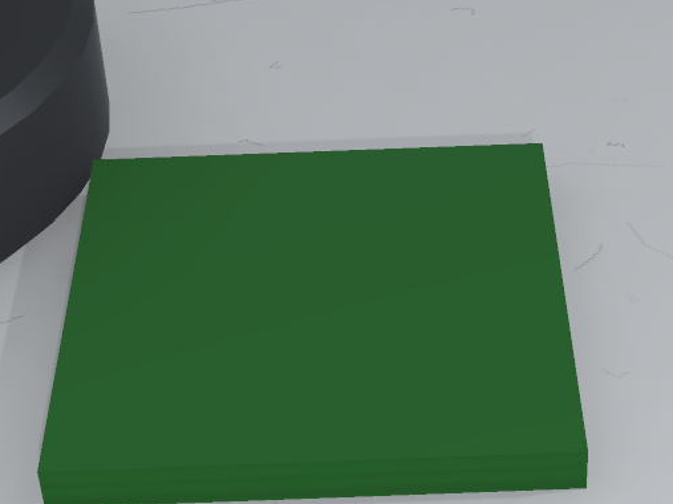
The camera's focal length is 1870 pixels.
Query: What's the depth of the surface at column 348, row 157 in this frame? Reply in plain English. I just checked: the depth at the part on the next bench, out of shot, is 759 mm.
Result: Roughly 393 mm from the viewpoint.
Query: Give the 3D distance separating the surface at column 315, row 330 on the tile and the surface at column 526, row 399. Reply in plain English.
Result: Around 43 mm.
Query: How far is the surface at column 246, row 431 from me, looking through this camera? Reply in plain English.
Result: Approximately 327 mm.
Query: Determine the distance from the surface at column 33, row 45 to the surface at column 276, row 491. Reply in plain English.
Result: That's roughly 114 mm.
